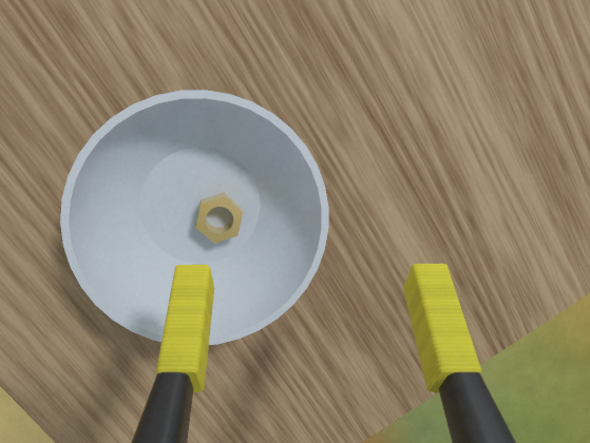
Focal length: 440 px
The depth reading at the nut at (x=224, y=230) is 202 millimetres.
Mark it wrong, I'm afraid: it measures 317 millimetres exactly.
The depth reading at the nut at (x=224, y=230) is 317 millimetres.
